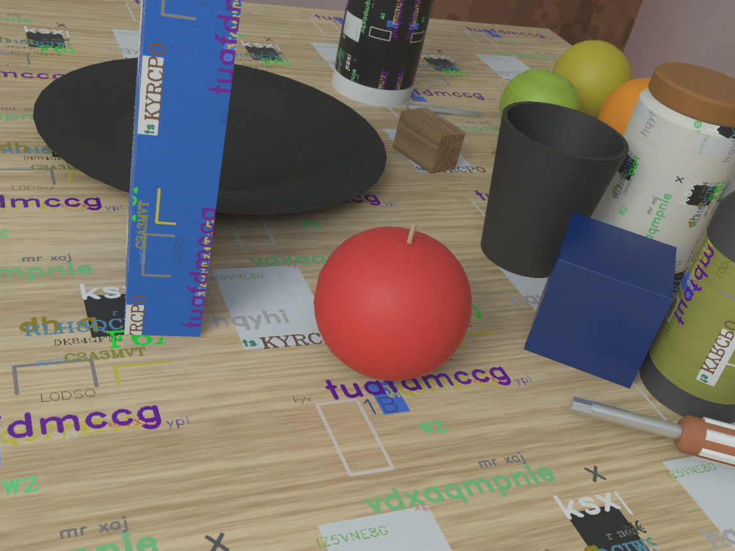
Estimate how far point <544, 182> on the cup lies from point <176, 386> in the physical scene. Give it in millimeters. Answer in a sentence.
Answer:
The segment joining point <544, 182> on the cup and point <176, 386> has a length of 240 millimetres.
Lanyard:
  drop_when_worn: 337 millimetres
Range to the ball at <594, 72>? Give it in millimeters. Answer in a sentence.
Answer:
The camera is separated from the ball at <594, 72> by 750 millimetres.
